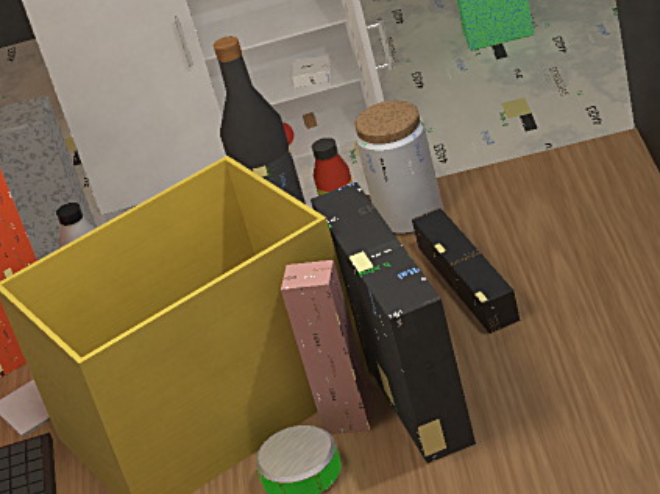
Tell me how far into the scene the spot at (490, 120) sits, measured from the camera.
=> 3.72 meters.
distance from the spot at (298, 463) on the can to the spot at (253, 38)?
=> 2.02 meters.
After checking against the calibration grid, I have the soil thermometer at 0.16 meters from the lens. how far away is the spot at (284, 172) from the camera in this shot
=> 2.03 meters.
